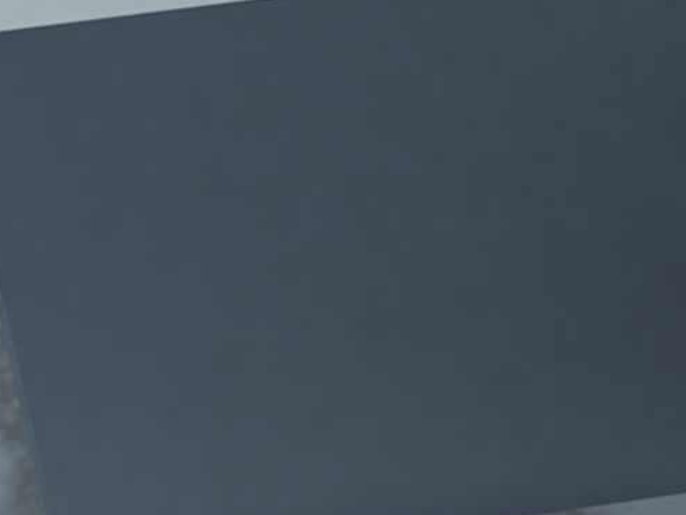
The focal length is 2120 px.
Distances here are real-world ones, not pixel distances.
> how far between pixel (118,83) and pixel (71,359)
5 inches.
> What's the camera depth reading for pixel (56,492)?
28.8 inches.
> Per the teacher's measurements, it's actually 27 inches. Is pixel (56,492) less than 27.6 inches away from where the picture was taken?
Yes.
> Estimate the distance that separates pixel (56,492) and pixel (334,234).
5.8 inches.
